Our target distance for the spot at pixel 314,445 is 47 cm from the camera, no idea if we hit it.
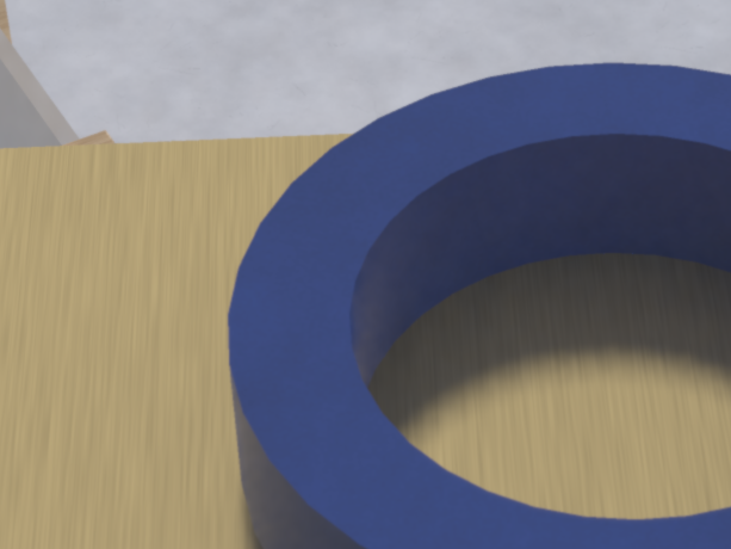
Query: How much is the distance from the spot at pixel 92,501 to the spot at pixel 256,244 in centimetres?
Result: The 3D distance between the spot at pixel 92,501 and the spot at pixel 256,244 comes to 4.3 cm.
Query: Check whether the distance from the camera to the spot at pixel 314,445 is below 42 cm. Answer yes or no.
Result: yes
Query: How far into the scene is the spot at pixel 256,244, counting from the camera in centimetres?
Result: Measured from the camera, the spot at pixel 256,244 is 38.8 cm away.
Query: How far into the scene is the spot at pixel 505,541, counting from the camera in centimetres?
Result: Seen from the camera, the spot at pixel 505,541 lies at a depth of 34.5 cm.
